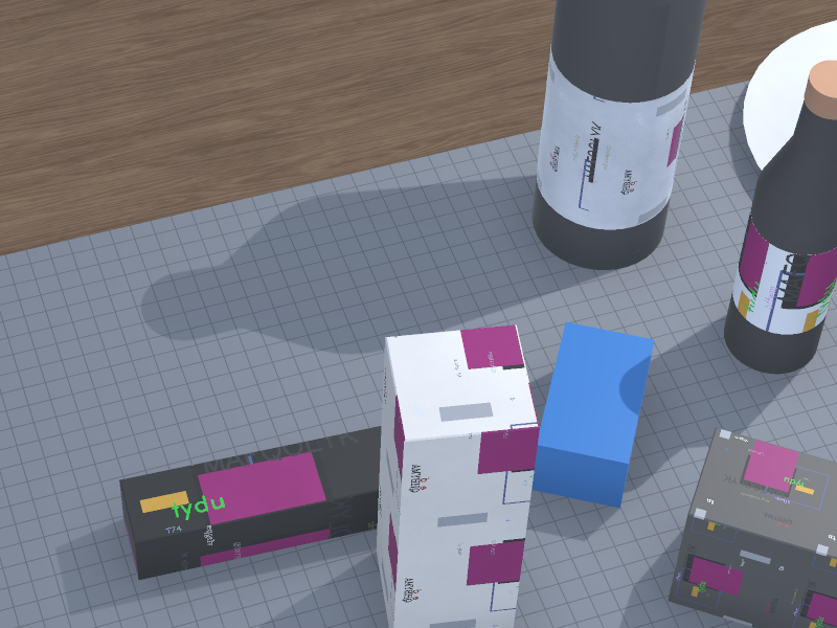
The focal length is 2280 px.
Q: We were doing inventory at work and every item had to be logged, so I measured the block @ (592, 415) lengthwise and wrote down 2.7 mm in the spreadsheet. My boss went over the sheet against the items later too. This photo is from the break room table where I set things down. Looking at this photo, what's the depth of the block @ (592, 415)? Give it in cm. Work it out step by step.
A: 2.7 mm can't be right, so I'll go by the picture.
True span ≈ 10.4 cm
Edge pixels: (574, 497), (608, 331)
Span in pixels = √((608 - 574)² + (497 - 331)²) = 169 px
Distance from the camera = focal length × true span / span in pixels = 2280 × 10.4 / 169 = 140.3 cm
